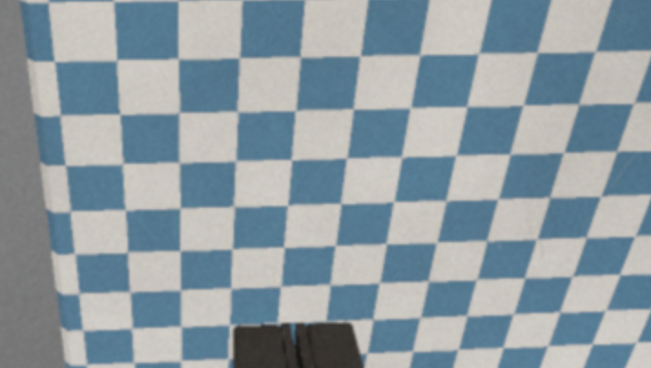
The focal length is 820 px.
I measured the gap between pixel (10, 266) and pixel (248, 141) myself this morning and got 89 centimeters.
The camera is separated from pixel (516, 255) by 24 centimeters.
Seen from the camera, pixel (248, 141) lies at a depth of 21 centimeters.
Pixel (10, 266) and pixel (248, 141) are 89 centimeters apart.
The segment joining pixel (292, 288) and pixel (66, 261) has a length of 6 centimeters.
